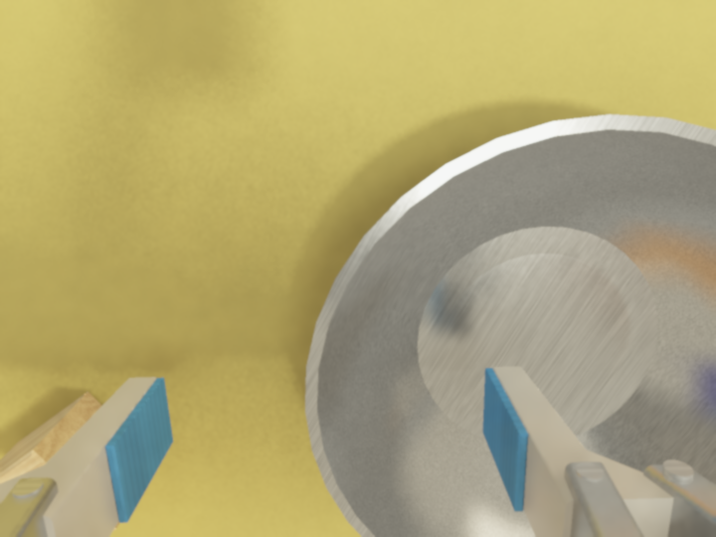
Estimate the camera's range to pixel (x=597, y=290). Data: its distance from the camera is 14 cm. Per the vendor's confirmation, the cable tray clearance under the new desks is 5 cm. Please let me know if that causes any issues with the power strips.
14 cm.

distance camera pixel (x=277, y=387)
15.2 cm.

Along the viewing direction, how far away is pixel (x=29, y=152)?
13.3 cm.

